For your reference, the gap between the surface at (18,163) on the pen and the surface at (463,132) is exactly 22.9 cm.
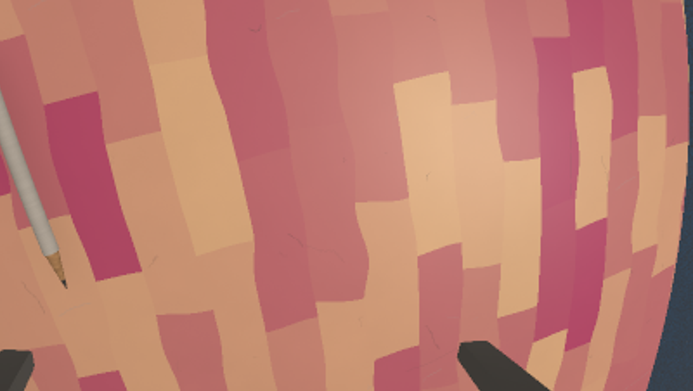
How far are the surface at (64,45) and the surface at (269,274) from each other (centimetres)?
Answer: Straight line: 15.6 cm.
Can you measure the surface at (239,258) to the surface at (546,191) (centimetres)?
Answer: 18.6 cm
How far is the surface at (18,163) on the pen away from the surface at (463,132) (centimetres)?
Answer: The stated value is 22.9 cm.
